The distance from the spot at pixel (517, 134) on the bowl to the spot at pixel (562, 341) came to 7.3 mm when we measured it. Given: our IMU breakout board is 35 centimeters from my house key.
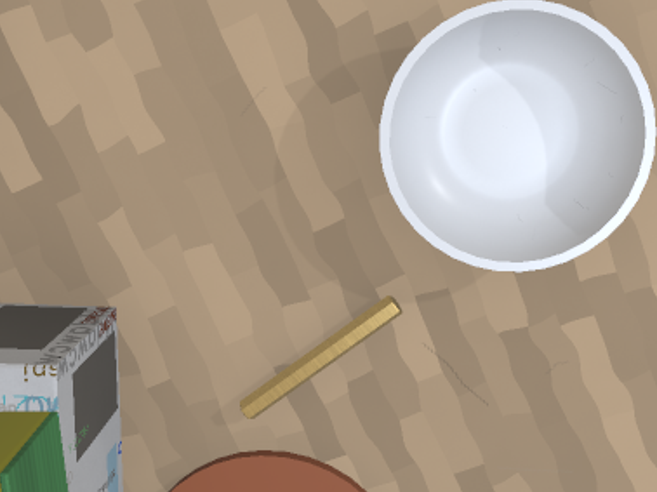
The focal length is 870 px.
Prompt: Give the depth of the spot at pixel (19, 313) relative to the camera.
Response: 29.3 centimeters

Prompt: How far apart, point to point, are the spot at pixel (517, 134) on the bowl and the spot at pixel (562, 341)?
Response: 7.3 mm can't be right. It looks like about 7.3 centimeters.

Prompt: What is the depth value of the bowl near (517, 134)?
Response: 26.9 centimeters

